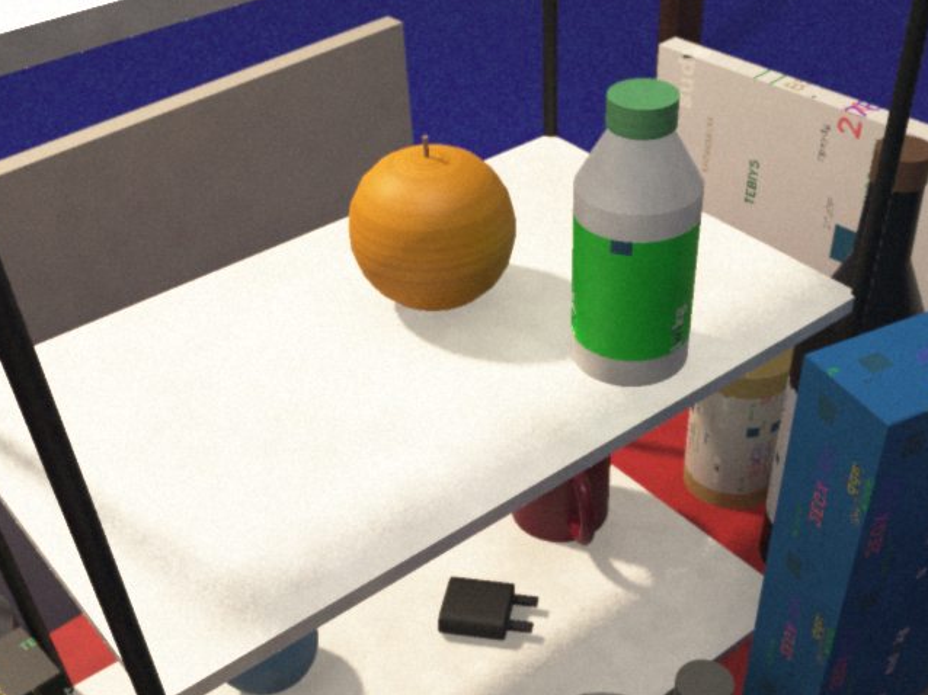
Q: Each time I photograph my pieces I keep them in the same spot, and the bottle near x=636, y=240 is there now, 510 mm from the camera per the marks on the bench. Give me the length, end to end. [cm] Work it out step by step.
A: Depth ≈ 51.0 cm (your figure)
Opposite edges: (631, 386), (642, 79)
Apparent span = √((642 − 631)² + (386 − 79)²) = 307 px
Focal length ≈ 1150 px
True span = depth × apparent span / focal length = 51.0 × 307 / 1150 = 13.6 cm
